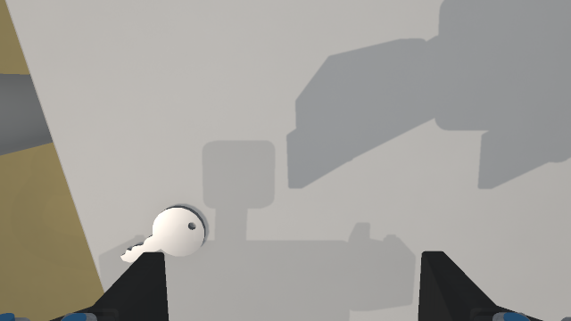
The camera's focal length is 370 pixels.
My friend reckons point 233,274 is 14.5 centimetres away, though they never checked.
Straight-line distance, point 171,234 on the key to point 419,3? roughly 15.9 centimetres
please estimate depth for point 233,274 Point 233,274 sits about 19.2 centimetres away.
